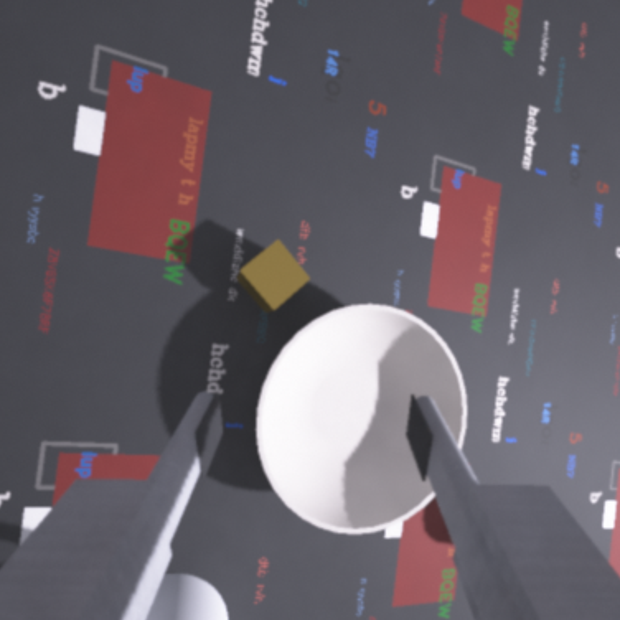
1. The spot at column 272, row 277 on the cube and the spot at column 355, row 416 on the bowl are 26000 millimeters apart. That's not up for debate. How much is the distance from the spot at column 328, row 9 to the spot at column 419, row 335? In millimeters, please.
256 millimeters
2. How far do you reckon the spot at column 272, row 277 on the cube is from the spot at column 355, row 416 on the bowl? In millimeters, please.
About 125 millimeters, going by the photo. Is 26000 millimeters a typo?
